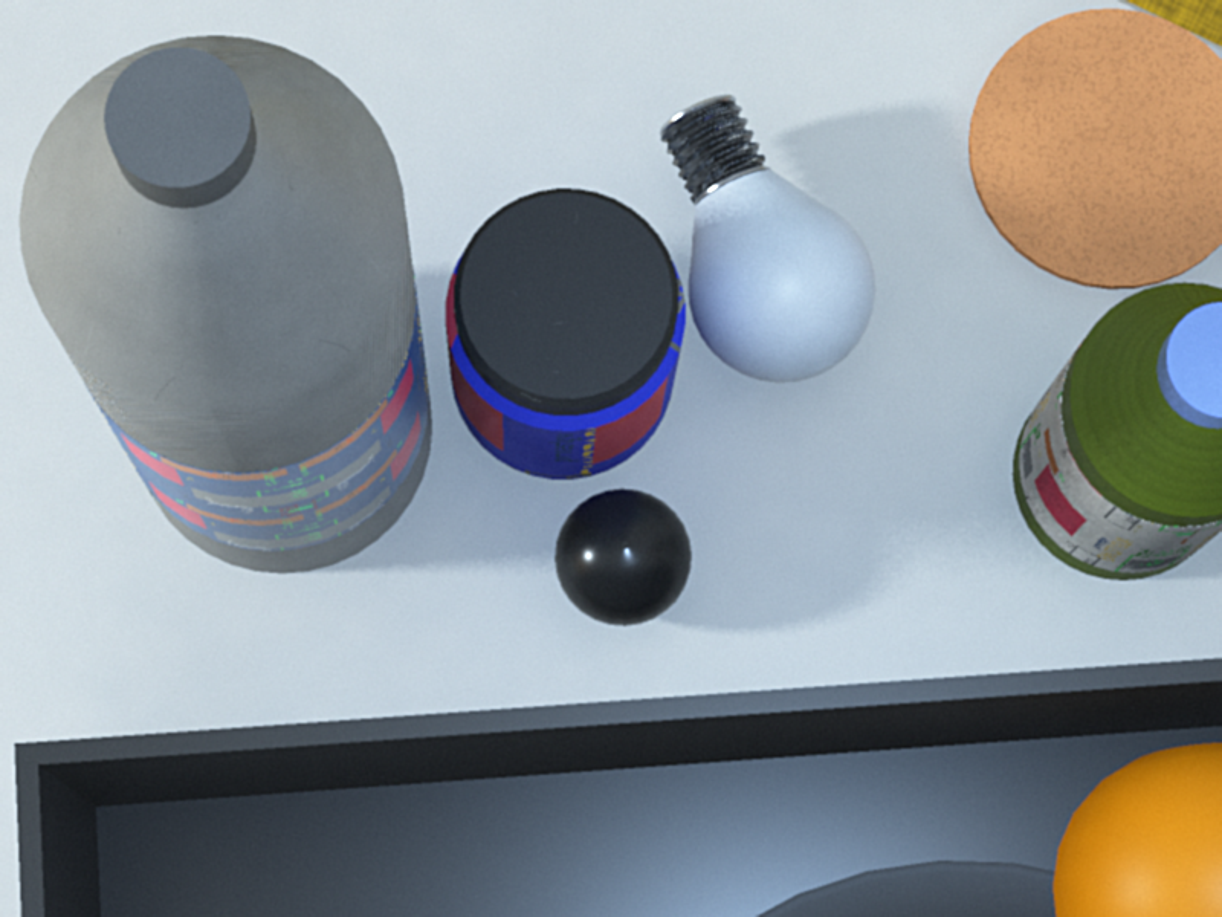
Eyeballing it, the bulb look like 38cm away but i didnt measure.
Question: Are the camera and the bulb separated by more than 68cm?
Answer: Yes

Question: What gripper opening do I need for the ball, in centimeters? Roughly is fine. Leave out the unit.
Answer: 4

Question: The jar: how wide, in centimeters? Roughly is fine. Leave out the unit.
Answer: 7

